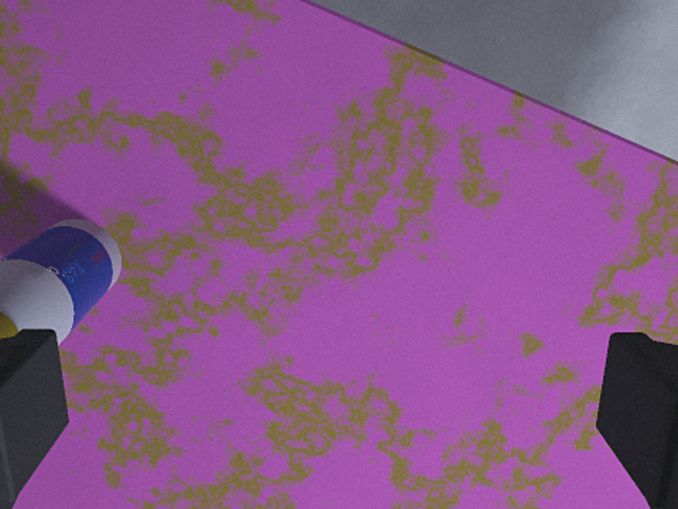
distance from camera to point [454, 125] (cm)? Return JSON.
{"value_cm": 32.3}
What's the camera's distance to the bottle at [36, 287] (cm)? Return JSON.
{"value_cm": 26}
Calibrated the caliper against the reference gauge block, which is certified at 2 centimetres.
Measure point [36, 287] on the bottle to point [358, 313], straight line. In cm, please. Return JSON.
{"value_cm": 16.9}
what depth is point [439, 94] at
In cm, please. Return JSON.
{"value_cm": 31.8}
